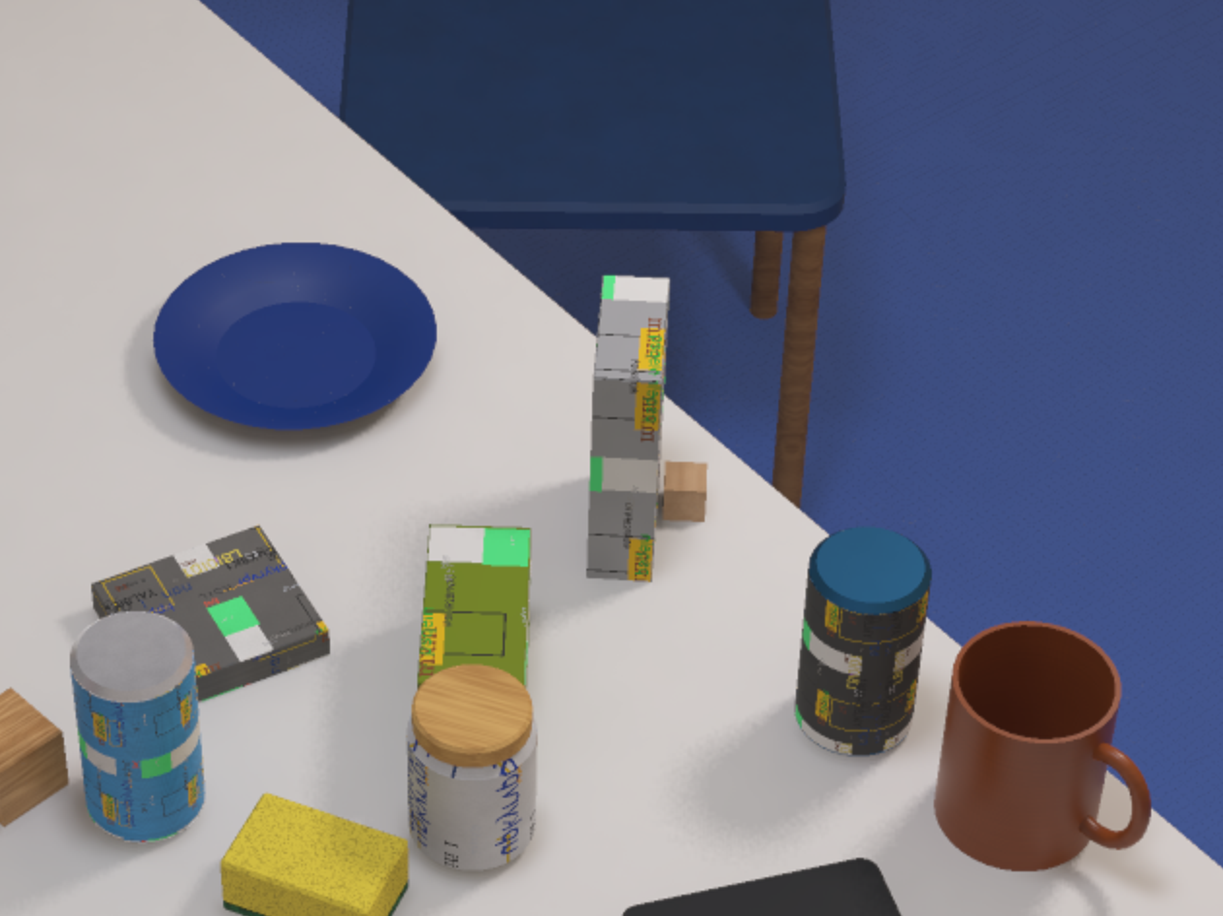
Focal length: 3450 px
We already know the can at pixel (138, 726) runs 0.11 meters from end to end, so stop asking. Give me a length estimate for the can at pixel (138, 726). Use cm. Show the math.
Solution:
Real span = 11.0 cm (as stated)
Answer: 11.0 cm
